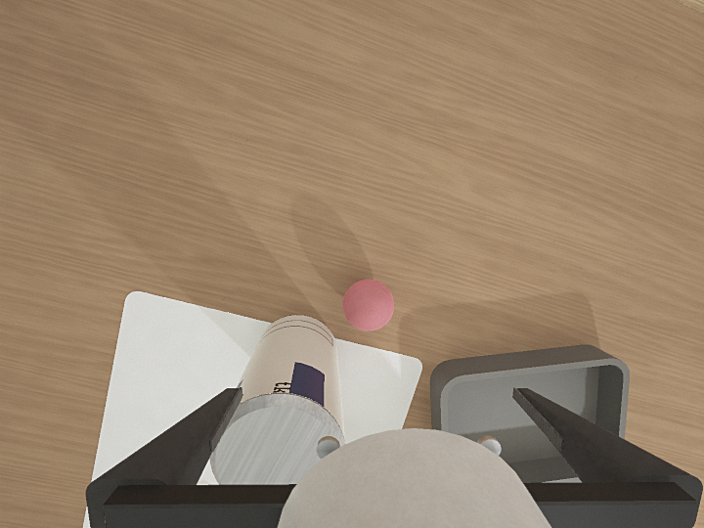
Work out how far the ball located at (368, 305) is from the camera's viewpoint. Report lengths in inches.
9.3

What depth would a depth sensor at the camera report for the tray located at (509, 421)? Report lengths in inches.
12

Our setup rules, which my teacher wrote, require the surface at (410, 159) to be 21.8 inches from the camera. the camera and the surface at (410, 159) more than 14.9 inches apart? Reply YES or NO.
NO

